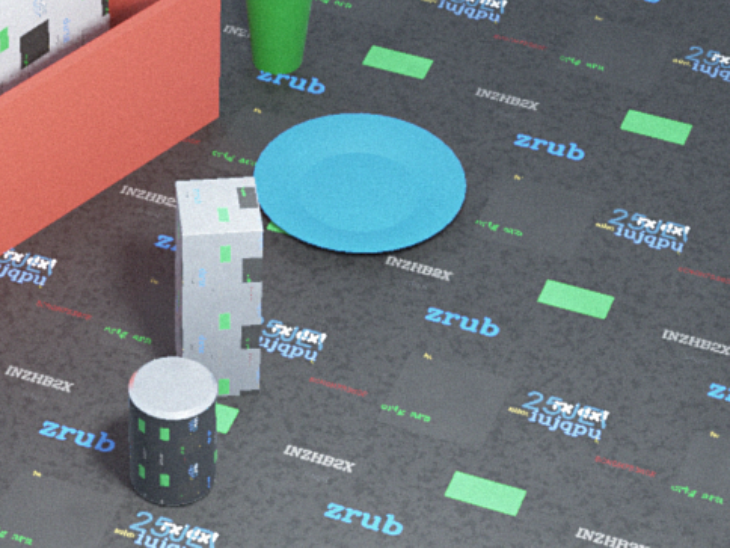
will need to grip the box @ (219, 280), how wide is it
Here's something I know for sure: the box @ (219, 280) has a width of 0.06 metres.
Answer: 0.06 metres
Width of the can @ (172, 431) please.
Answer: 0.06 metres
